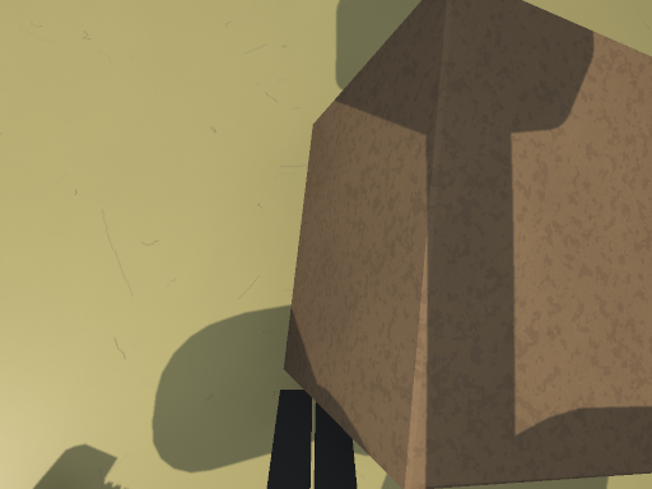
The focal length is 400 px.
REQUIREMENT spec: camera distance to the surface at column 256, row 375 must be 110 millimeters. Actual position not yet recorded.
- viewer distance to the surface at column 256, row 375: 139 millimeters
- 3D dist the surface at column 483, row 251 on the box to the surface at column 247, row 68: 114 millimeters
